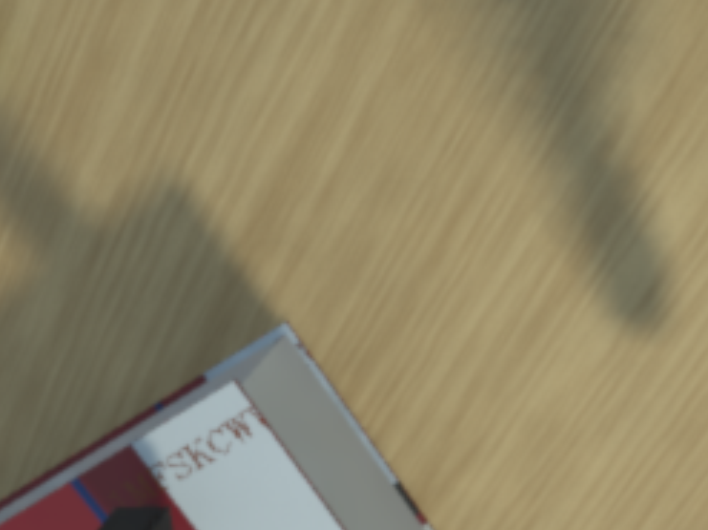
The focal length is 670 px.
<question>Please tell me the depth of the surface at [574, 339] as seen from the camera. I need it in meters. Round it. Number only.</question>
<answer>0.14</answer>
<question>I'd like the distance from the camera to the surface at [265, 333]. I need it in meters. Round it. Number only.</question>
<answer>0.15</answer>
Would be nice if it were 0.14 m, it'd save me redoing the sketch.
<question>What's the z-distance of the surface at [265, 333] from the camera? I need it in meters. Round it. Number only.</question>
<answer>0.15</answer>
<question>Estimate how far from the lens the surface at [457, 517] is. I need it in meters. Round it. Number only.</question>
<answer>0.15</answer>
